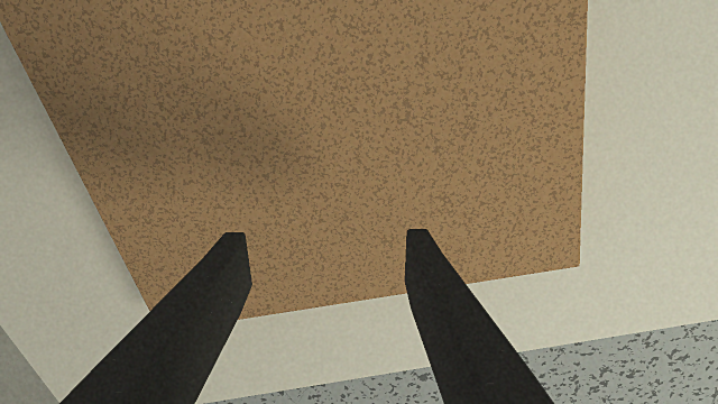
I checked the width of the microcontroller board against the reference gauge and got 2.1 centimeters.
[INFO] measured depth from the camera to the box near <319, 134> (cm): 19.2
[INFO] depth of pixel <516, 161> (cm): 19.6
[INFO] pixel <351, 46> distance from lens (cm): 17.5
